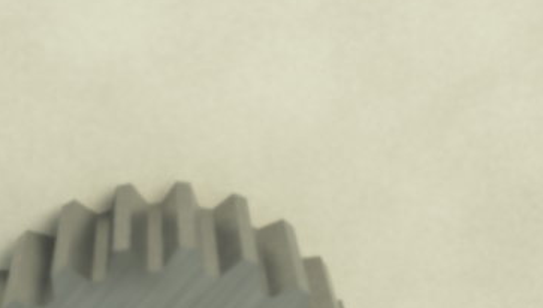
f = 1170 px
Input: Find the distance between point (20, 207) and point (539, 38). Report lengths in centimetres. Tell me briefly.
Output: Looks like 7.4cm.
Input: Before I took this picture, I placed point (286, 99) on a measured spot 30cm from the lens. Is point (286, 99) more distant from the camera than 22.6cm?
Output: yes
